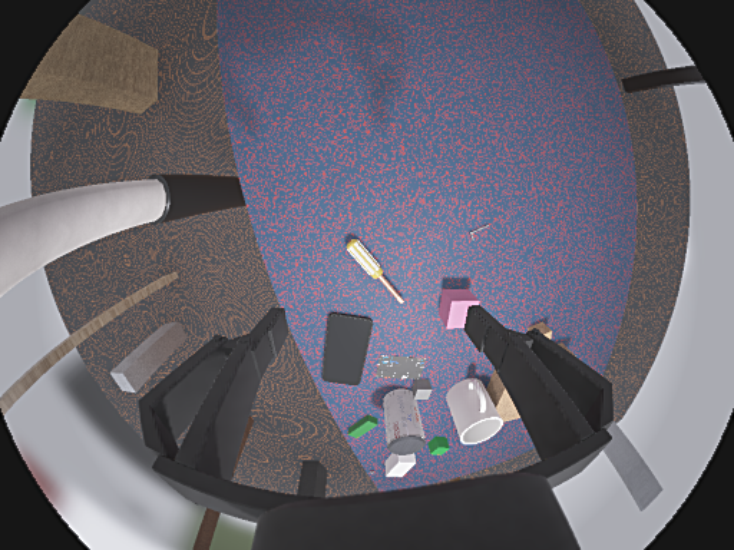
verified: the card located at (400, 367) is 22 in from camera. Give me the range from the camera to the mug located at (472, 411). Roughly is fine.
It's 19 in away.
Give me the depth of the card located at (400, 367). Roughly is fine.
That's 22 in.
